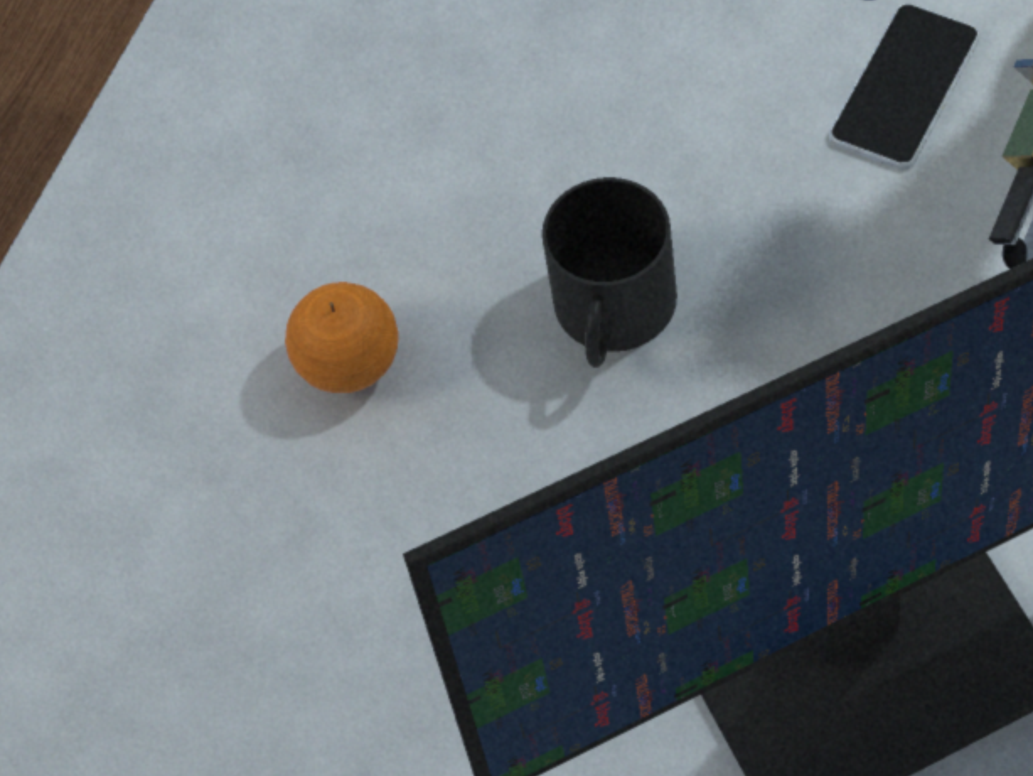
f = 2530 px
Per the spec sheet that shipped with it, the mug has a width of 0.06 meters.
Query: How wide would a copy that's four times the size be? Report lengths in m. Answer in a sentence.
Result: It works out to 0.24 meters.
